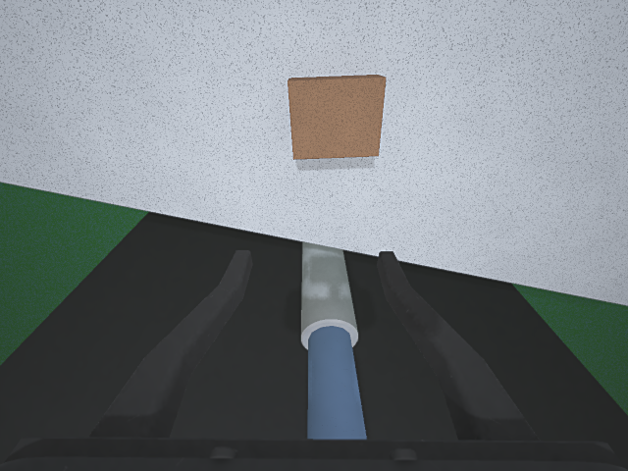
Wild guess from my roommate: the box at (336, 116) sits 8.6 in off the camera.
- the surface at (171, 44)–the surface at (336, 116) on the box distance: 6.1 in
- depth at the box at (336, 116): 9.6 in
